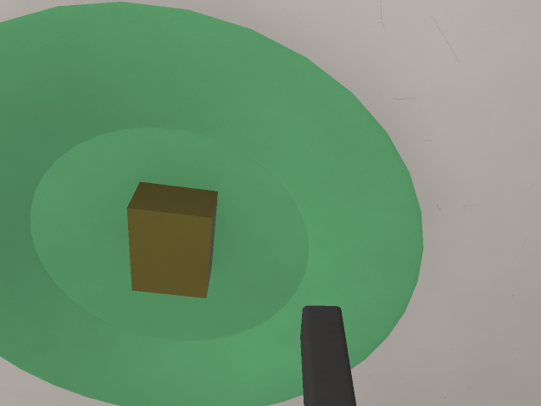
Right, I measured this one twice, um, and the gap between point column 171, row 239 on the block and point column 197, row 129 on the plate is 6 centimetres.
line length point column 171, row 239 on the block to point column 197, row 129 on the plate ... 6 centimetres
